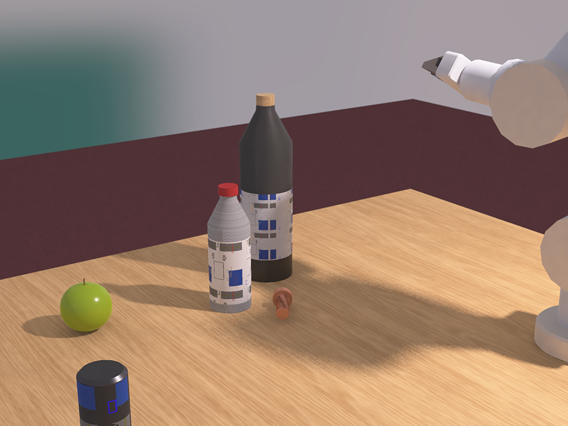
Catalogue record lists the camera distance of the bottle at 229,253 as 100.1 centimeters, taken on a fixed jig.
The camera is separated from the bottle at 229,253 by 100.1 centimeters.
